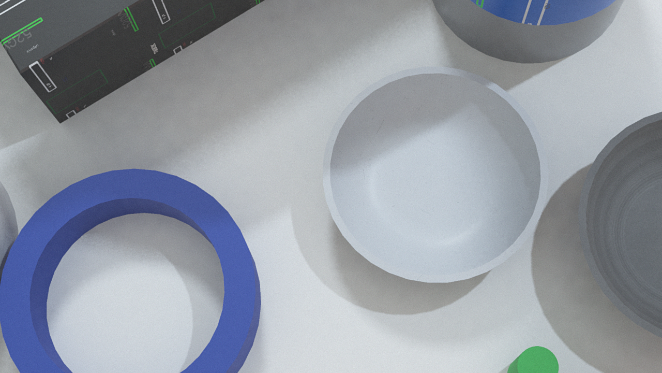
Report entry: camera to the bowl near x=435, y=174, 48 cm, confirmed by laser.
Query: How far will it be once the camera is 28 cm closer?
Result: That would be 20 cm.
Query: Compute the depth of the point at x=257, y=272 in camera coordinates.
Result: 47.4 cm from the camera.
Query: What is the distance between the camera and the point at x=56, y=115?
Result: That's 48.6 cm.
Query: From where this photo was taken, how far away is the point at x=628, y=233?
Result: Depth: 47 cm.
